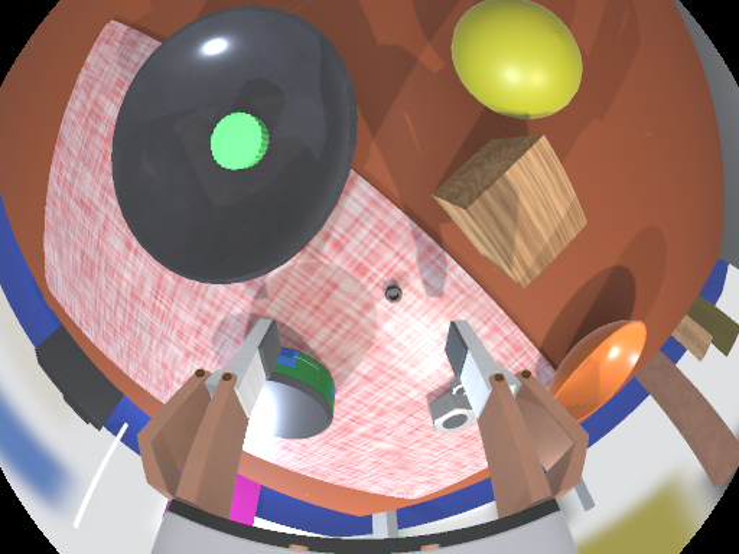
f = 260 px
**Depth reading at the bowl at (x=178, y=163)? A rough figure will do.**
12cm

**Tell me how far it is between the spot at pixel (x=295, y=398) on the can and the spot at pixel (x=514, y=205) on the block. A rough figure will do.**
17cm

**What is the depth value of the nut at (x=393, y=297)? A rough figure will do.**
16cm

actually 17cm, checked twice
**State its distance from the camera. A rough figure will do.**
17cm

